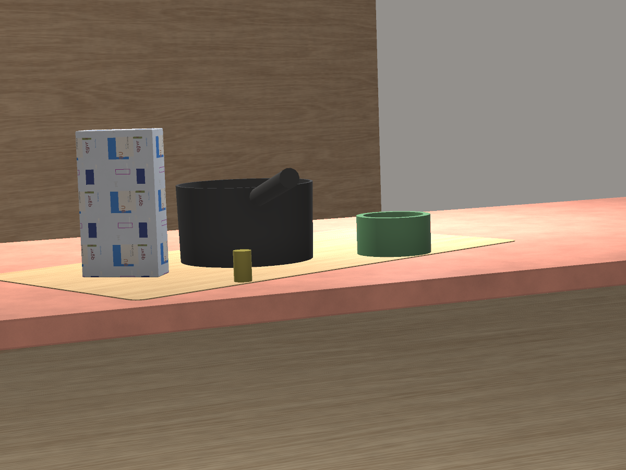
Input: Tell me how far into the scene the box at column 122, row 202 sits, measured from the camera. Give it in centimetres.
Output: 160 cm
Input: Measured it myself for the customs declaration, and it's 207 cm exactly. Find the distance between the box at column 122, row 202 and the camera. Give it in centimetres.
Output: 207 cm
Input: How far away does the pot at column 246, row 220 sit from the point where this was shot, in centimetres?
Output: 214 cm
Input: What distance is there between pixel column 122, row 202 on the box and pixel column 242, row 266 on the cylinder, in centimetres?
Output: 22 cm
